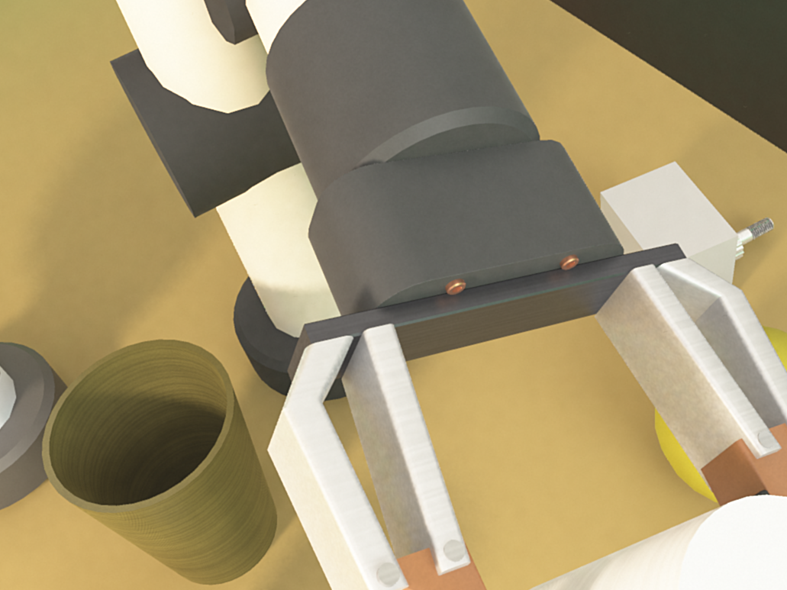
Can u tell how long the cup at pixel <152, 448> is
11.9 centimetres.
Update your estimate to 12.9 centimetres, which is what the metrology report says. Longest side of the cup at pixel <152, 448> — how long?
12.9 centimetres.
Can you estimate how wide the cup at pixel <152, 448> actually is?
8.6 centimetres.
